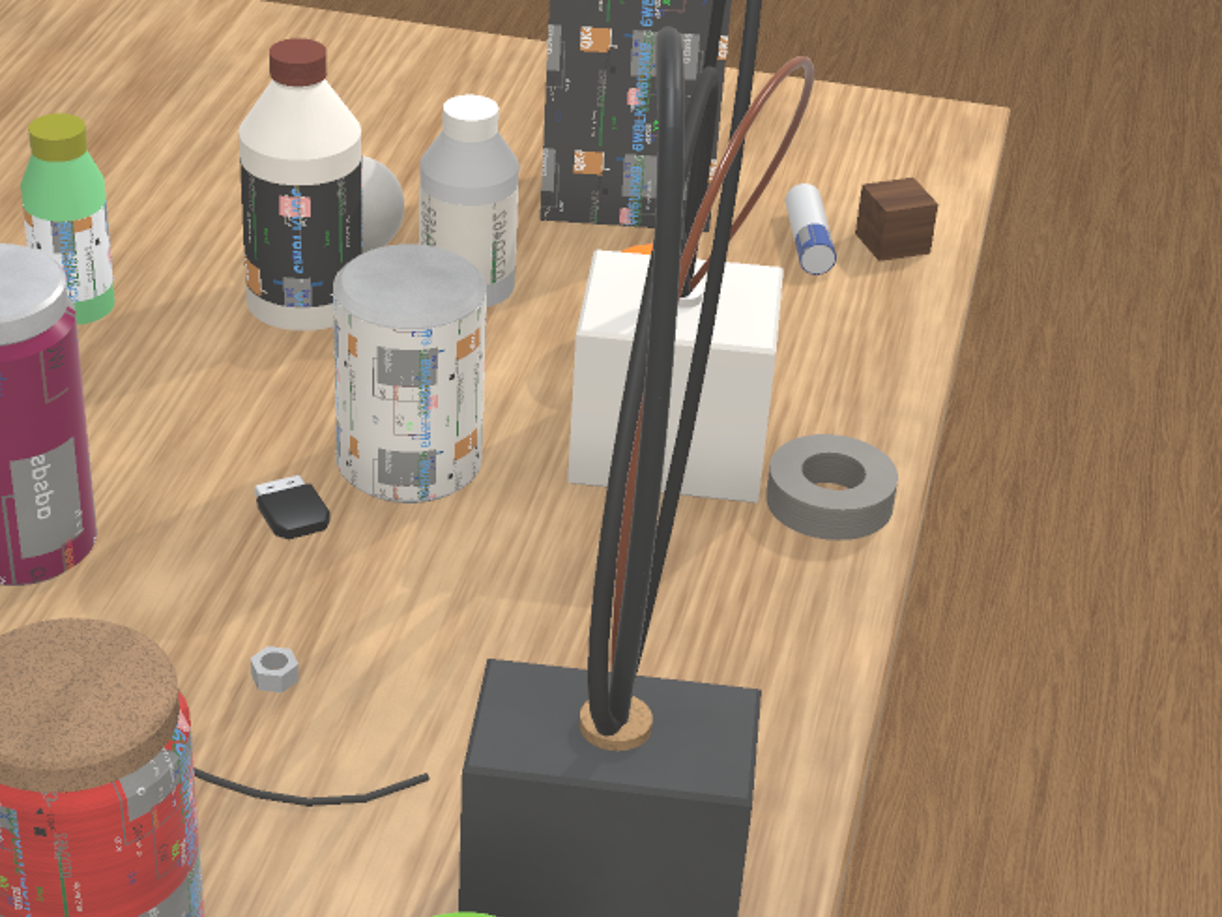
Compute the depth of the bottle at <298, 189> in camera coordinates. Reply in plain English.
Relative to the camera, the bottle at <298, 189> sits at a depth of 123.8 cm.
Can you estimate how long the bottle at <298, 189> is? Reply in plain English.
The true length of the bottle at <298, 189>, not its pixel size, is 15.9 cm.
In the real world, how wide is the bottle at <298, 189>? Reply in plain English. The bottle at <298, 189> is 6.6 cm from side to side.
The bottle at <298, 189> has a width of 6.6 cm.
